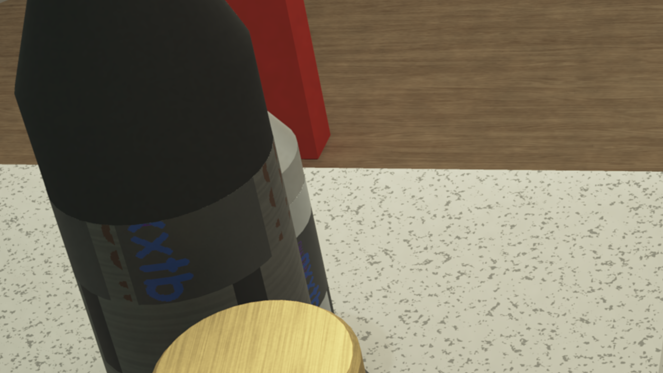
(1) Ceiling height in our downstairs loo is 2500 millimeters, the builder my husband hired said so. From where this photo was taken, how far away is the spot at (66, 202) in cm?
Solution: Roughly 44.8 centimeters from the viewpoint.
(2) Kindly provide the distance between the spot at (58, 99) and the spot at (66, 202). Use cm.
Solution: About 3.8 centimeters, straight-line.
